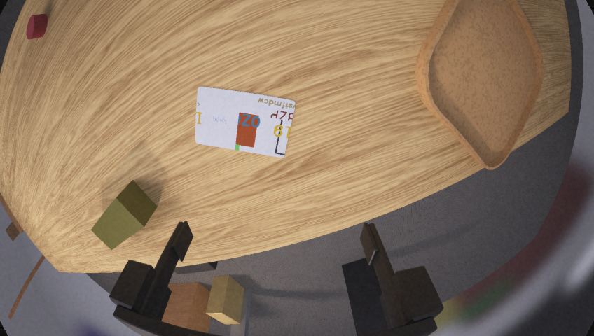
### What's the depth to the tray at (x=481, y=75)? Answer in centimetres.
14.8 cm

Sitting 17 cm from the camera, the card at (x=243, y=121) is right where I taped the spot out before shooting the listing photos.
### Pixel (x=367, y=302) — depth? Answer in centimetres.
123 cm

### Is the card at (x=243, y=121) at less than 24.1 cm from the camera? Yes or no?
Yes

